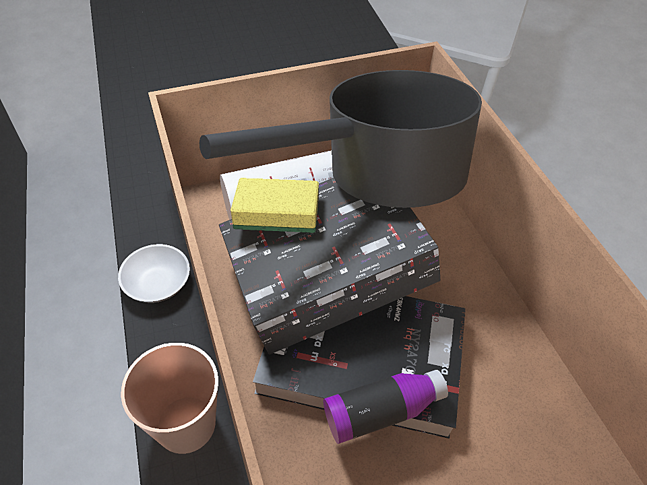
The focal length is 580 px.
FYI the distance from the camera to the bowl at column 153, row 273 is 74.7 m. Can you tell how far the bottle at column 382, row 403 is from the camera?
57.1cm
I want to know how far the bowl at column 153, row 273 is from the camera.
I think there's been a mix-up: it looks like 74.7cm, not 74.7 m.
